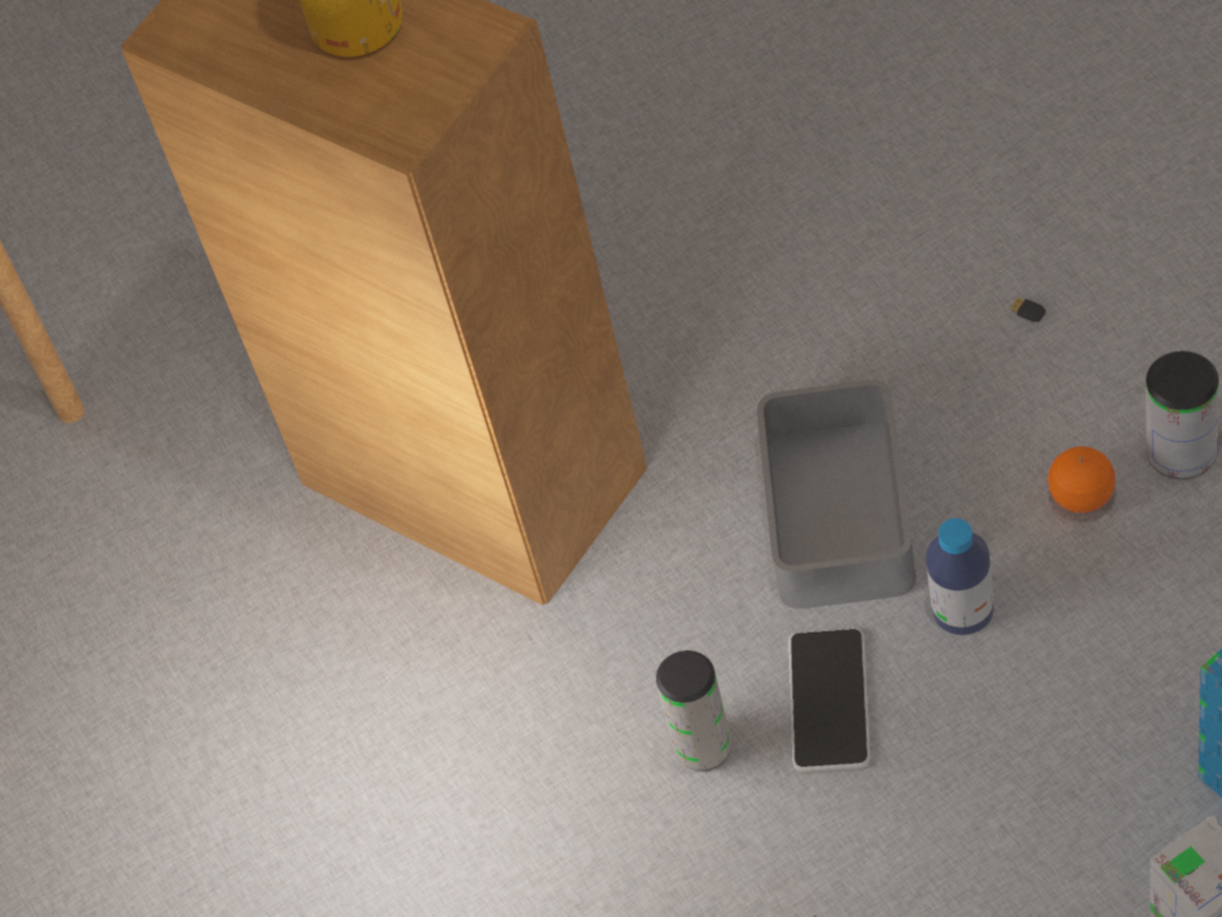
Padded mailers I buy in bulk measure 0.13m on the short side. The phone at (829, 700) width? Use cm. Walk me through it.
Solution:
Distance from the camera: about 285.1 cm
Opposite edges: (790, 701), (867, 698)
Span in the image = sqrt((867 - 790)^2 + (701 - 698)^2) = 77 px
Focal length: about 3120 px
Physical span = distance from the camera * span in the image / focal length = 285.1 * 77 / 3120 = 7.0 cm
